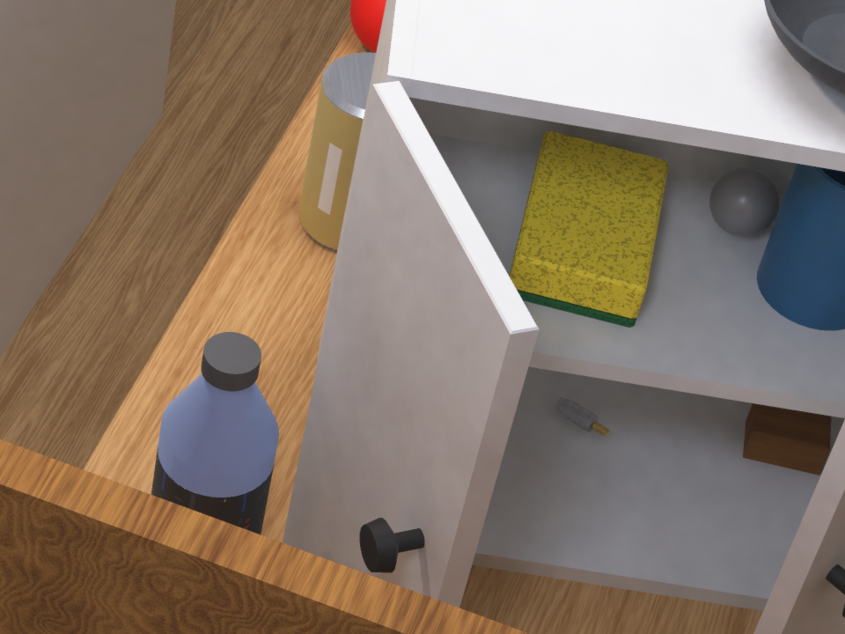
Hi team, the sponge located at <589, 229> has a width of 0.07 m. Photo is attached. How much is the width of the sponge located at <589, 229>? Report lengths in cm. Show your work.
Real size ≈ 7.0 cm (as stated)
No estimate is needed, so the answer is 7.0 cm.
